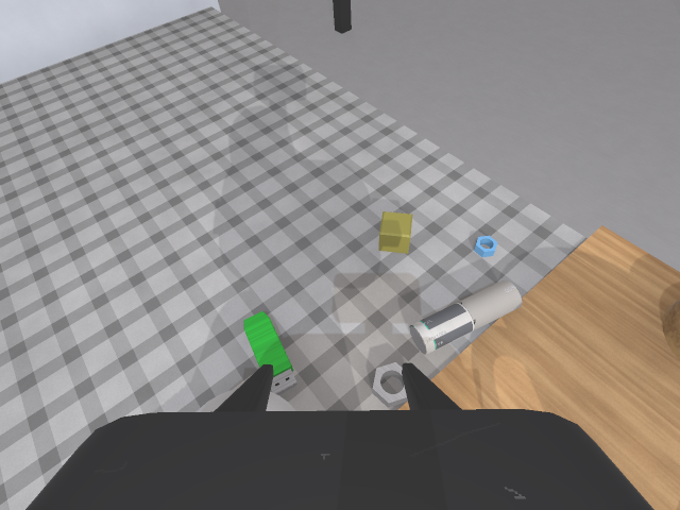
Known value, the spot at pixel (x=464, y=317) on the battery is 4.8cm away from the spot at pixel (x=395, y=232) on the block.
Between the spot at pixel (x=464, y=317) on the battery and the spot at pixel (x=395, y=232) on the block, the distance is 4.8cm.
